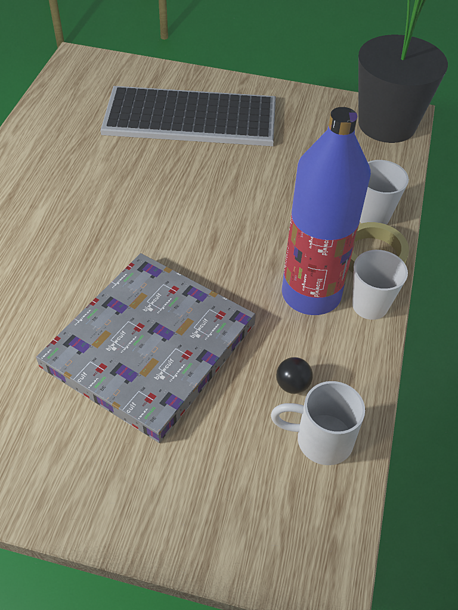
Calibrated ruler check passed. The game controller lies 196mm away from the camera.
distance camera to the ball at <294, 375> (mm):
896
